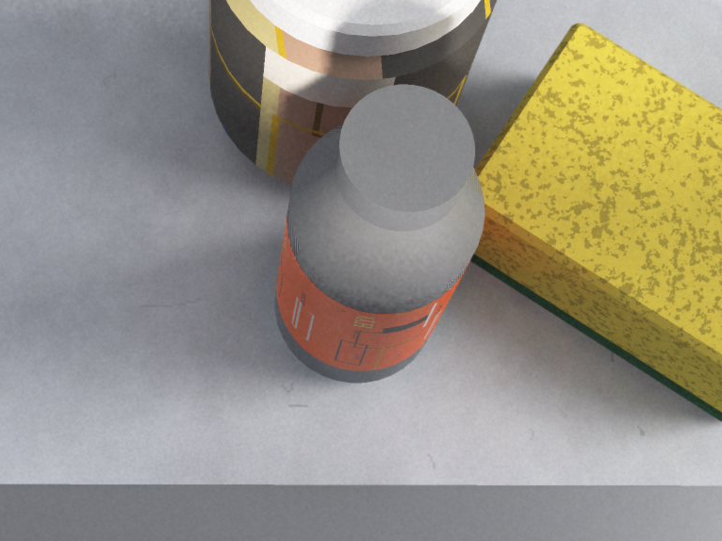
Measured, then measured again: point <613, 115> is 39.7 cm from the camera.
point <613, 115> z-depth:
39.7 cm.
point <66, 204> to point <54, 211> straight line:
0.4 cm.
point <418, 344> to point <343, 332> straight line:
3.3 cm.
